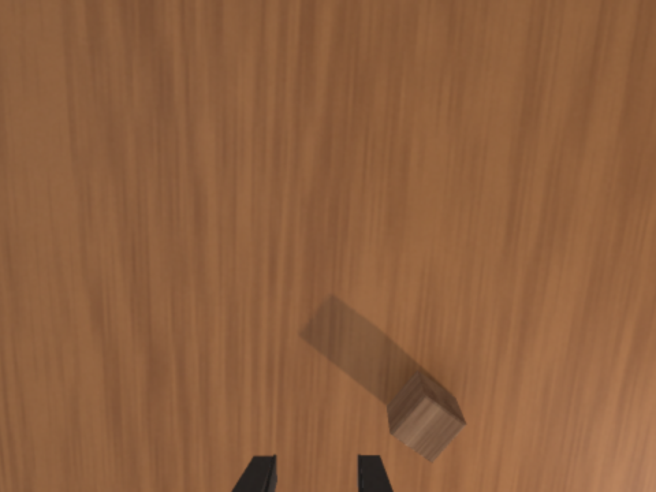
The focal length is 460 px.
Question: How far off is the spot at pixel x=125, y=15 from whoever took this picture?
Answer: The camera is 23.6 cm from the spot at pixel x=125, y=15.

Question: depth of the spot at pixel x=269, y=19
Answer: About 23.2 cm from the camera.

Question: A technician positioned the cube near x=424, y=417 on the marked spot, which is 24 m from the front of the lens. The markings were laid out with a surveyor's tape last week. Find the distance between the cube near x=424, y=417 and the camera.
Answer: 24 m can't be right. It looks like about 24 cm.

